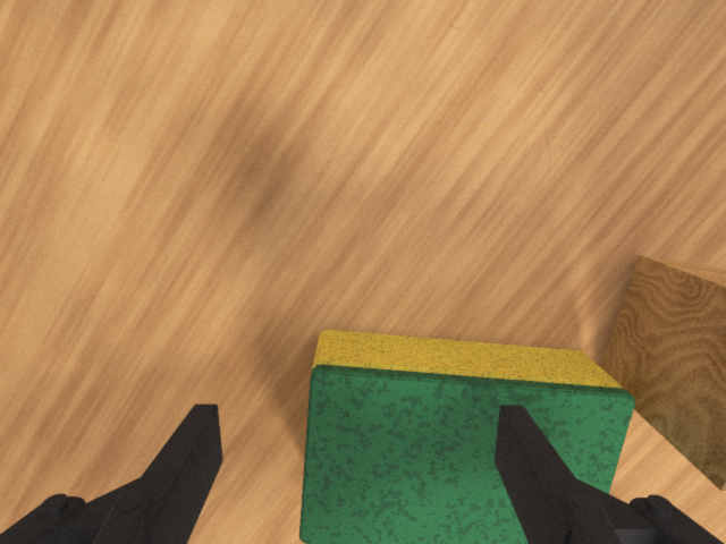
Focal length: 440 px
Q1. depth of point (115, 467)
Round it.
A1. 8 inches

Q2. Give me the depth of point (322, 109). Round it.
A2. 6 inches

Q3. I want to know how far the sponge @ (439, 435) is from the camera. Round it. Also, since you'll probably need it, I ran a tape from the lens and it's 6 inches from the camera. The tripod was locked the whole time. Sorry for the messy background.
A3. 6 inches

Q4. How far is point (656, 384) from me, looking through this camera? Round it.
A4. 6 inches

